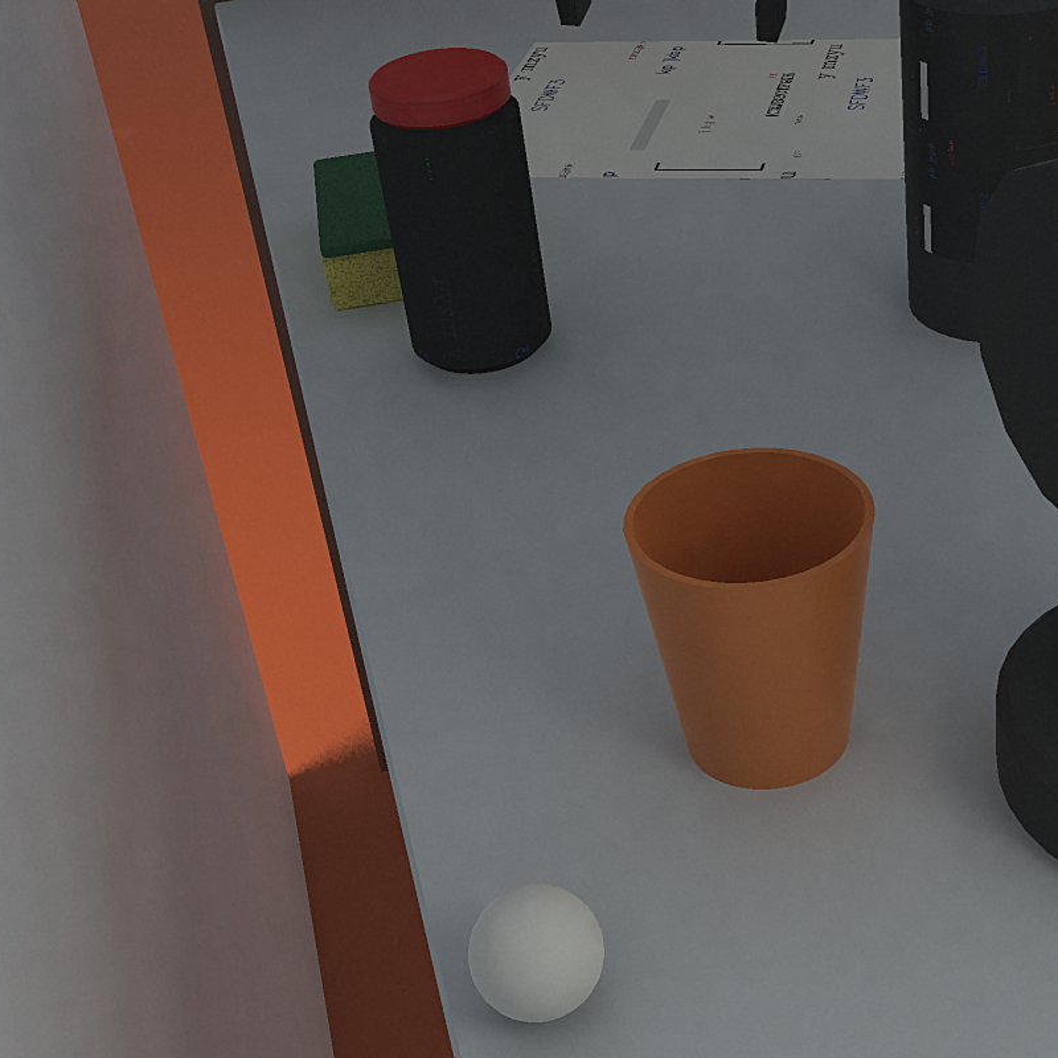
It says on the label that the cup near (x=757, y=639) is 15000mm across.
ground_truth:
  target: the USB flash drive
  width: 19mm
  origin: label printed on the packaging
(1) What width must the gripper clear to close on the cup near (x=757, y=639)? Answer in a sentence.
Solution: It looks closer to 70mm, so I'd double-check that 15000mm.
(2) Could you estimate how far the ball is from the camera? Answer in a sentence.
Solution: The camera is 556mm from the ball.
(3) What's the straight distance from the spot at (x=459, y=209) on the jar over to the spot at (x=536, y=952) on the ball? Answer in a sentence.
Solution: The distance is about 404mm.
